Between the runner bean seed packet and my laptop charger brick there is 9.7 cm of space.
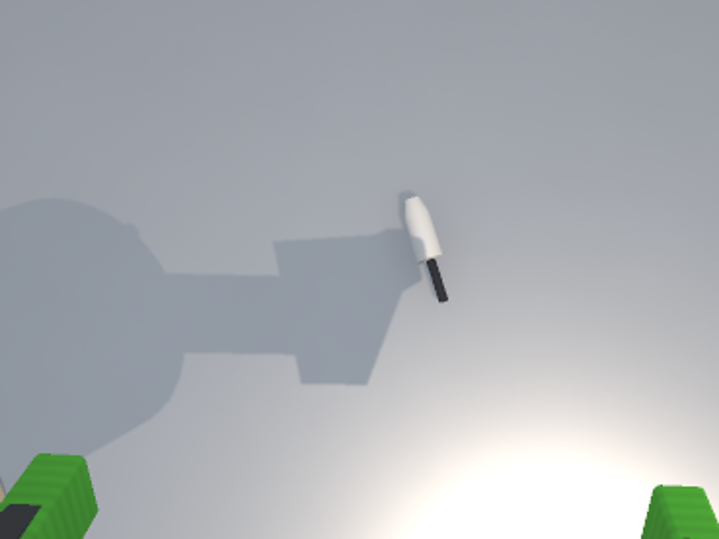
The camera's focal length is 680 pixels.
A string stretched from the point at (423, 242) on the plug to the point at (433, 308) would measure 2.8 cm.
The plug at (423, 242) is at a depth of 26.8 cm.
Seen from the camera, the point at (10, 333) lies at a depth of 27.7 cm.
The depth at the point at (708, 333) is 26.8 cm.
